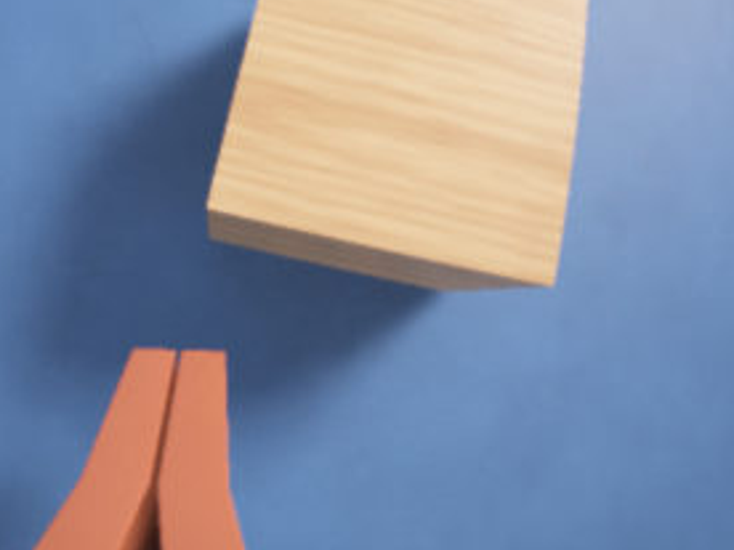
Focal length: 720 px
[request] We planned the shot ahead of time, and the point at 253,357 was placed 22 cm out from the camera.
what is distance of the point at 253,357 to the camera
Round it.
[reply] 22 cm
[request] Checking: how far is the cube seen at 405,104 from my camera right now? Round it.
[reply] ~15 cm
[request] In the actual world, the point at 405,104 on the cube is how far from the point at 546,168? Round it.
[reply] ~4 cm
